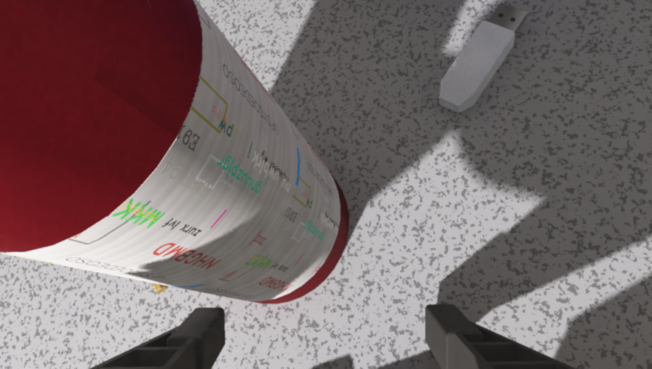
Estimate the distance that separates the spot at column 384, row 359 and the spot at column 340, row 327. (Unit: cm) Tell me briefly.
About 2 cm.
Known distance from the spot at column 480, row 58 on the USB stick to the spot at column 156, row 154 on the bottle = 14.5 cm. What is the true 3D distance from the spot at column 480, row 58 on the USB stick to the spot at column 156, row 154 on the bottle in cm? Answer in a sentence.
I get 14.5 cm.
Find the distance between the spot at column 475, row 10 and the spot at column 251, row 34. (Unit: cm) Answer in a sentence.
It comes to 10.7 cm.
